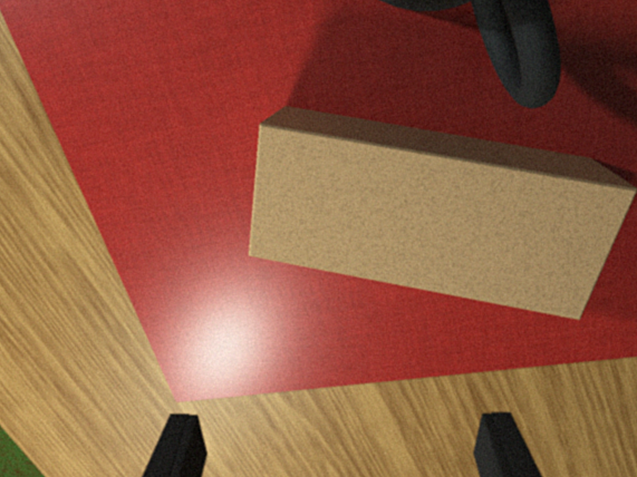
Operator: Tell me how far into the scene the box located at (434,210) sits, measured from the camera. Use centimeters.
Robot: Roughly 17.5 cm
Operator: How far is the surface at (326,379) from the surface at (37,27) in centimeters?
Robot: Roughly 22.6 cm
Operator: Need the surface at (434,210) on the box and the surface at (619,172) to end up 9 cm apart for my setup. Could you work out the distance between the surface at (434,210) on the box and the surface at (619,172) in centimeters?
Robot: Roughly 9.3 cm
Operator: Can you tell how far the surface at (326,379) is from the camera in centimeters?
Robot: Roughly 27.2 cm
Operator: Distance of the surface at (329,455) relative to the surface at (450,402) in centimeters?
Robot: Roughly 8.5 cm
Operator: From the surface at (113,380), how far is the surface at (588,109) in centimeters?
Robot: Roughly 29.8 cm
